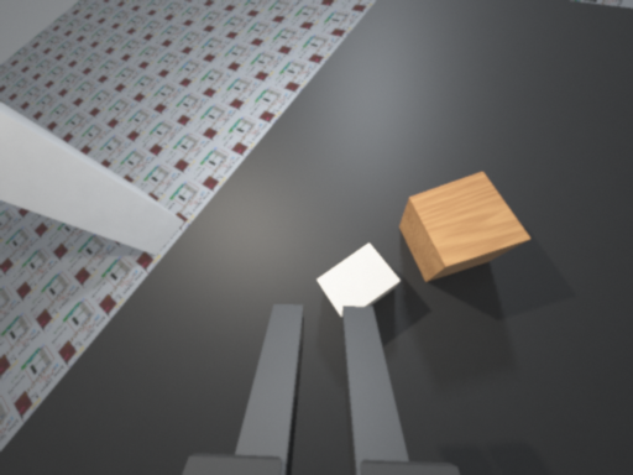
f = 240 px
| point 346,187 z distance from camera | 0.27 meters. |
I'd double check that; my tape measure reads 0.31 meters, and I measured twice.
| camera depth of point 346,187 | 0.31 meters. |
